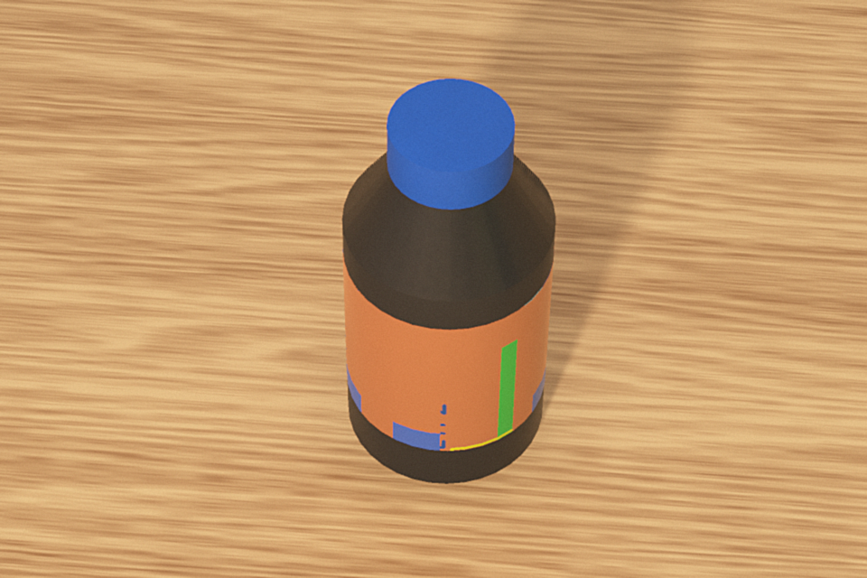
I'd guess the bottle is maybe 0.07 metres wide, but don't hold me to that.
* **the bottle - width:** 0.05 metres
